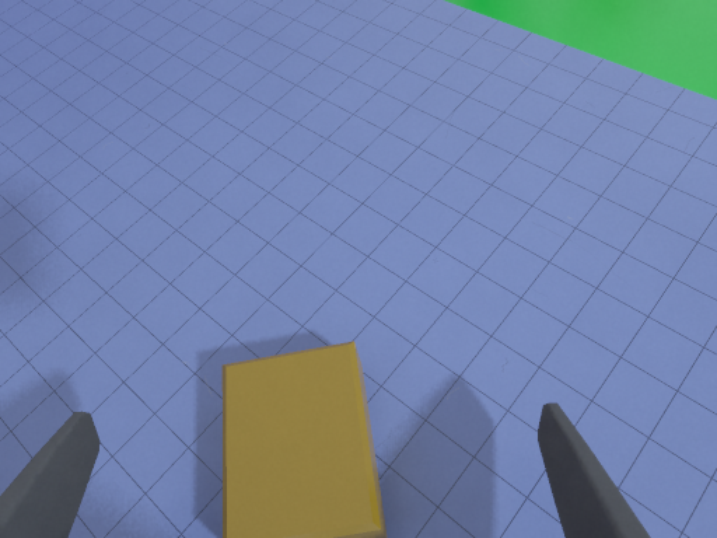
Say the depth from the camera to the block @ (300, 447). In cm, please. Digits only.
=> 12.6
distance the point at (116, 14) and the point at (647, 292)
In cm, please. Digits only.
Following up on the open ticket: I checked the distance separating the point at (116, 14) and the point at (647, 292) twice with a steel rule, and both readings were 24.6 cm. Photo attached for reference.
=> 24.6
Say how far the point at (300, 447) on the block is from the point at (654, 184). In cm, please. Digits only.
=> 12.9
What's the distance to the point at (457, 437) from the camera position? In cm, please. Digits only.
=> 14
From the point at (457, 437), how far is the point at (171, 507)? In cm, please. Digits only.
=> 7.2
